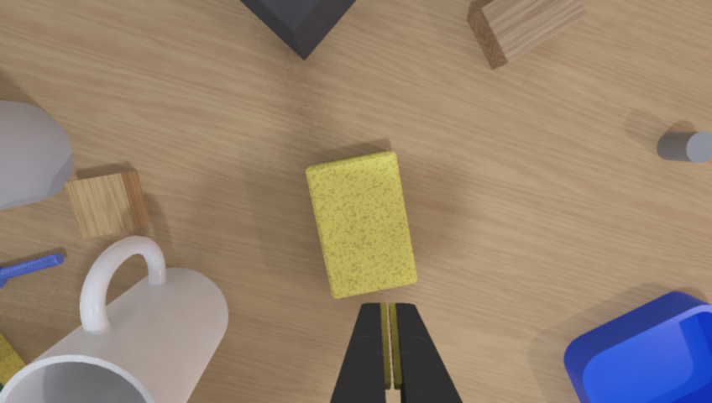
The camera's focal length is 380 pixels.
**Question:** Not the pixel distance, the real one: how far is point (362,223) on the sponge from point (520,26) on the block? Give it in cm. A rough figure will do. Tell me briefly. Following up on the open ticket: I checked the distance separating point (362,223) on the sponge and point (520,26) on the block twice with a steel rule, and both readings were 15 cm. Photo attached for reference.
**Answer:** Straight line: 15 cm.

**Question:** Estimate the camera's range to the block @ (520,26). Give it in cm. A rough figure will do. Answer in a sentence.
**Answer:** The depth is 23 cm.

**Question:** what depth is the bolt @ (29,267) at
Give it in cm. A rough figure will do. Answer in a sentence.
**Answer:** It's 25 cm away.

